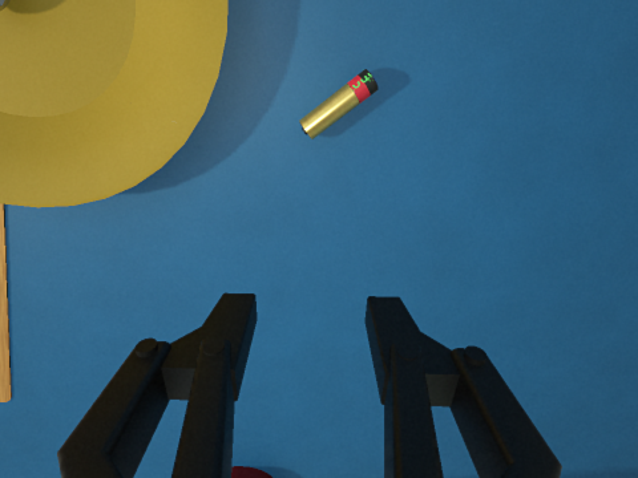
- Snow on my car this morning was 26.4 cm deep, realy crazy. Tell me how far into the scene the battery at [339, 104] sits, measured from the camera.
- 20.4 cm
